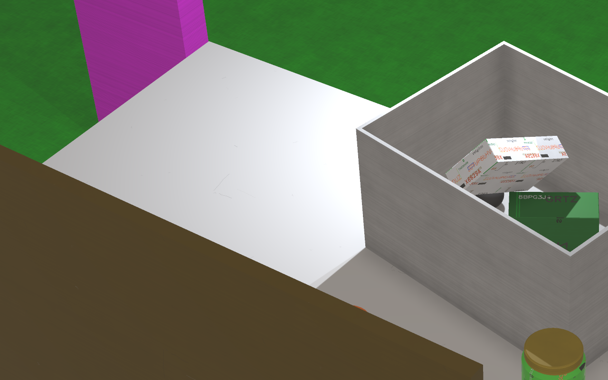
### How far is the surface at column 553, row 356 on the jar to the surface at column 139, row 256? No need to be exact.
approx. 57 cm

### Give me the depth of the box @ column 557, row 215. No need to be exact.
approx. 228 cm

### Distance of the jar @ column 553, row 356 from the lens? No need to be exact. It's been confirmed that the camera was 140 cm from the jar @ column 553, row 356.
140 cm

